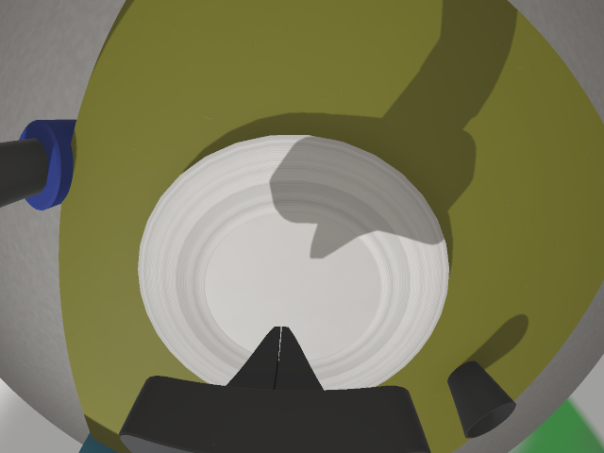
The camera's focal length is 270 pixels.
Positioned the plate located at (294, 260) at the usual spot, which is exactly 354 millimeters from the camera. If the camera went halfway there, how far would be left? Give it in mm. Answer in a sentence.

It works out to 177 millimeters.

